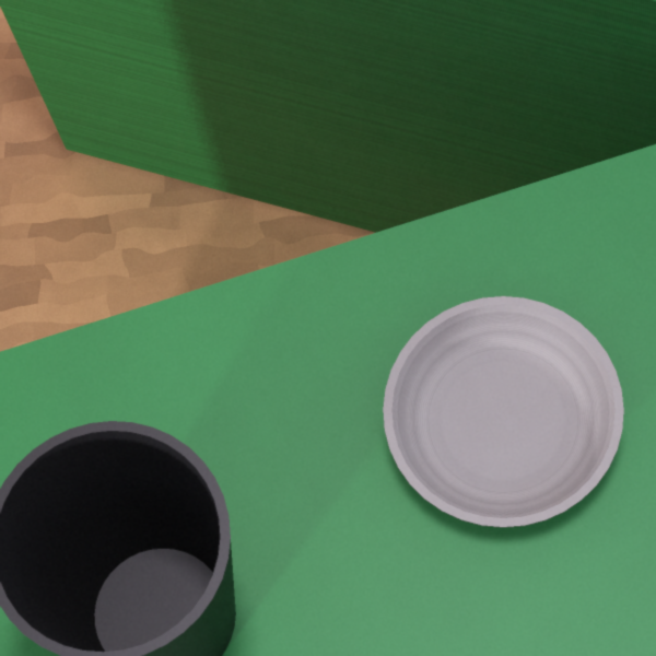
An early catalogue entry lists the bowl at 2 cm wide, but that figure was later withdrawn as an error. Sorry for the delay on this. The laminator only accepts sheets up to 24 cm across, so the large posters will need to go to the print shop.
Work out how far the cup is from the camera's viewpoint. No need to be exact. Around 74 cm.
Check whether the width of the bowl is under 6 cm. no
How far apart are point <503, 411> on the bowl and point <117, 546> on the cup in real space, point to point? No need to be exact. 14 cm or so.
